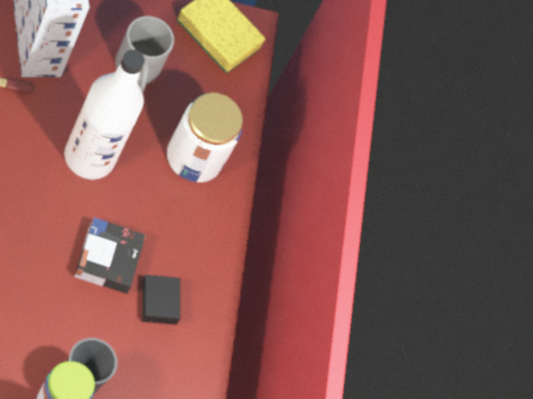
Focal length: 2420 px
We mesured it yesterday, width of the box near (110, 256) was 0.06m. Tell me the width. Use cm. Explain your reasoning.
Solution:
True size ≈ 6.0 cm (from the question)
No estimate is needed, so the answer is 6.0 cm.
